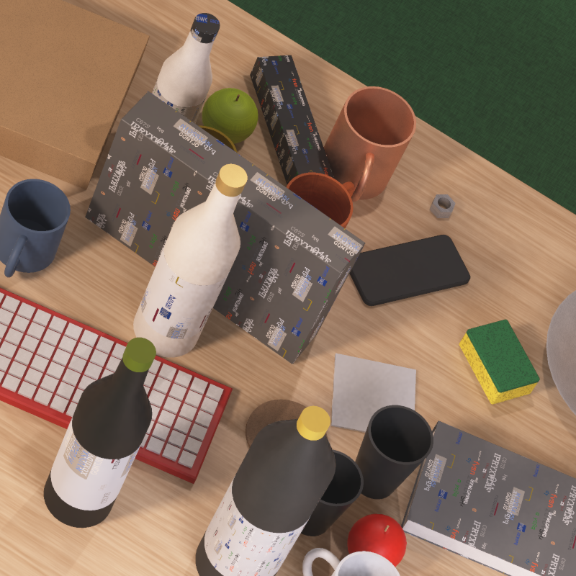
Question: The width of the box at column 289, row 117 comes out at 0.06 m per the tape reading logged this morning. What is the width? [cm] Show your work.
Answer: True size ≈ 6.0 cm, as given
No estimate is needed, so the answer is 6.0 cm.
